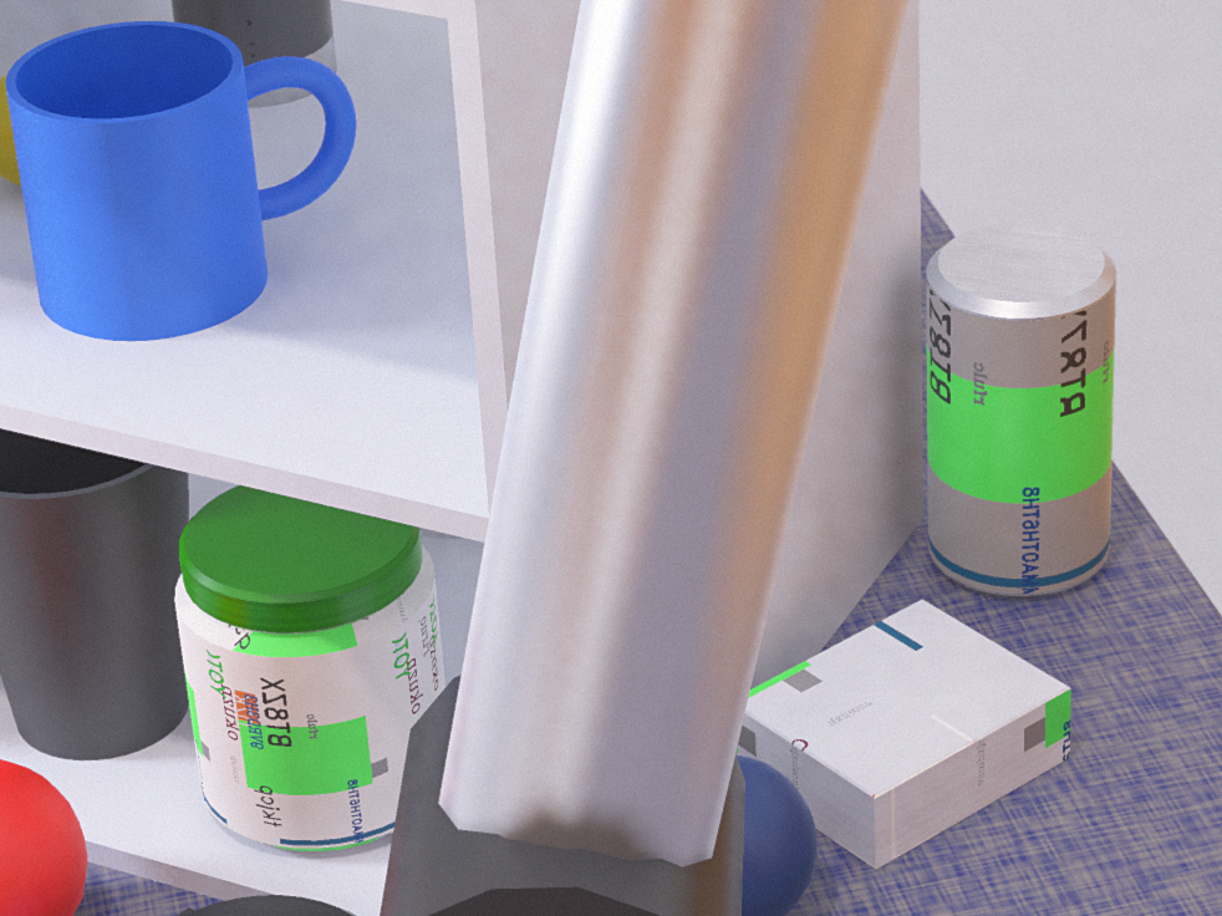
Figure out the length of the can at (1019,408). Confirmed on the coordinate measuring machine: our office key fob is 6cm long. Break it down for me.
Depth: about 126.5 cm
Endpoints: (1021, 223), (1021, 598)
Size in the image = 598 - 223 = 375 px
Focal length: about 3570 px
Real size = depth * size in the image / focal length = 126.5 * 375 / 3570 = 13.3 cm
